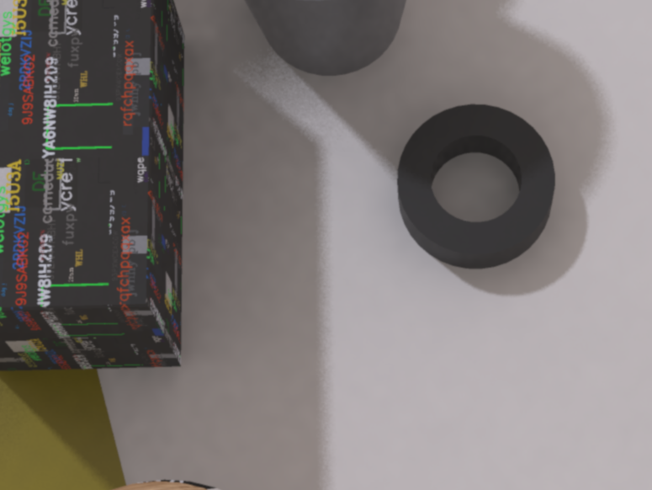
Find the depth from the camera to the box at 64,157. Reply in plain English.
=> Close to 25.8 inches.
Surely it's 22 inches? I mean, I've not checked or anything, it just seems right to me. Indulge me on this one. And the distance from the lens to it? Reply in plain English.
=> That's 25.8 inches.
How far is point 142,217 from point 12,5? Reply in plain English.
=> That's roughly 3.4 inches.
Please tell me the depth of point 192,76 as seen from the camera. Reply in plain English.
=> Looks like 29.7 inches.
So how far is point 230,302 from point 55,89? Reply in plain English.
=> I get 4.3 inches.
